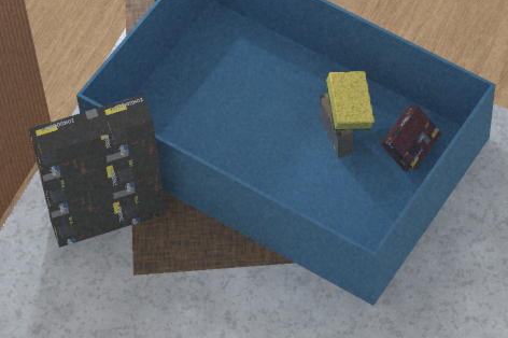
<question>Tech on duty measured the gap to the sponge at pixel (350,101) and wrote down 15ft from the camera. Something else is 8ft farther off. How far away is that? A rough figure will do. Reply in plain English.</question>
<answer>It works out to 23ft.</answer>
